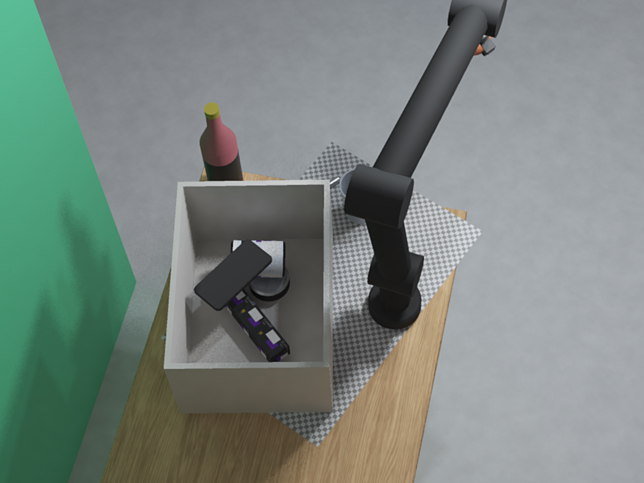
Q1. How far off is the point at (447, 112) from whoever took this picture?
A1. 358cm.

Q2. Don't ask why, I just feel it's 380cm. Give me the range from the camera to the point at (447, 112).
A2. 358cm.

